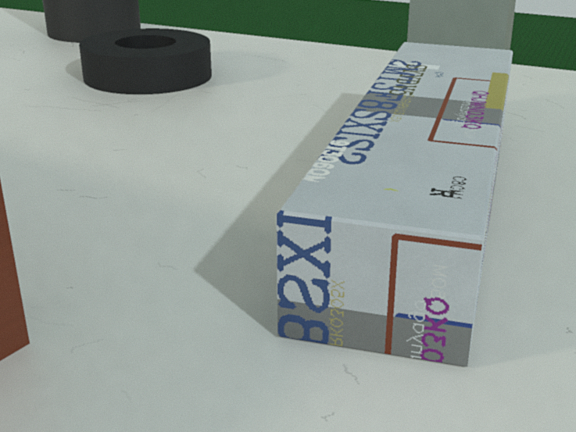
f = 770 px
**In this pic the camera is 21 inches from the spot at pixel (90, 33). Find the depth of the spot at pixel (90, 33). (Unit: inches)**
21 inches.

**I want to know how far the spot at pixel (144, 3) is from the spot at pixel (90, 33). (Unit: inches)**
186.5 inches.

